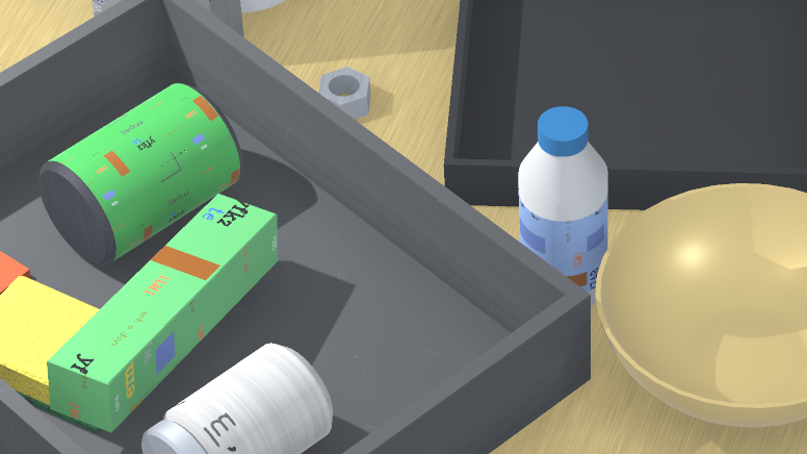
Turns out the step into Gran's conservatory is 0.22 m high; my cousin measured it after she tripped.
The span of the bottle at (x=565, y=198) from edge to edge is 0.05 m.
